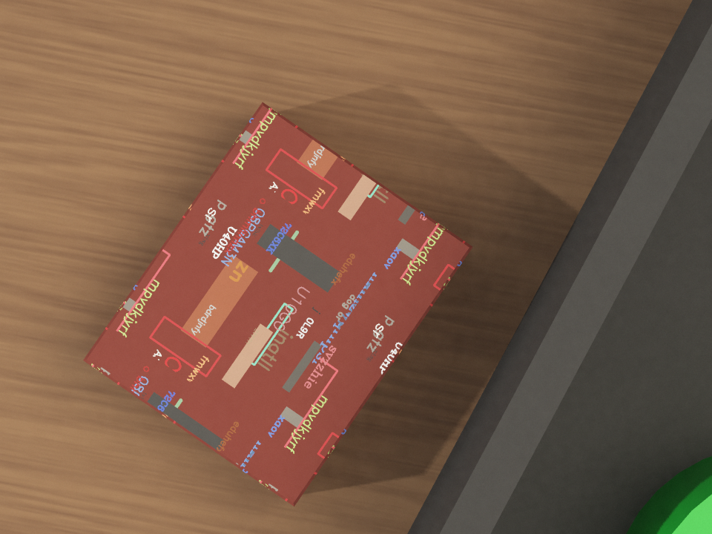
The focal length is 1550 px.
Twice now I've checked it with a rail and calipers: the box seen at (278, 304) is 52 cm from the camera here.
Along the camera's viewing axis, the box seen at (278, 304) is 52 cm out.
